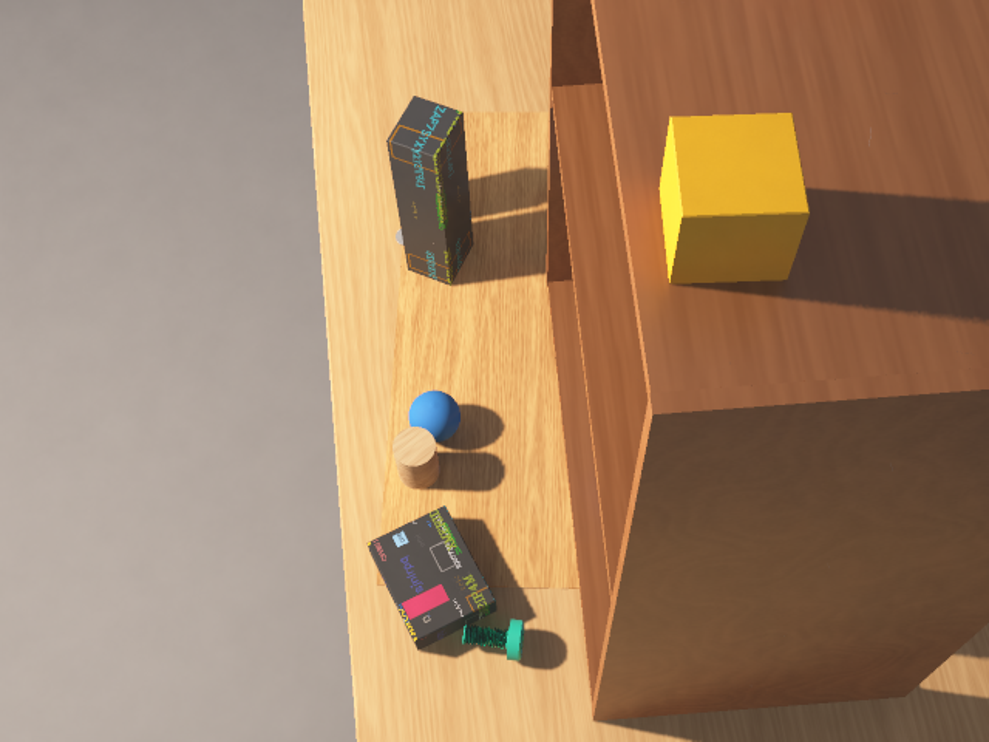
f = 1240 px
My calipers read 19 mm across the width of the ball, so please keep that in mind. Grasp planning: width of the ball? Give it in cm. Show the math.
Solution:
Actual size = 1.9 cm (from the question)
No estimate is needed, so the answer is 1.9 cm.
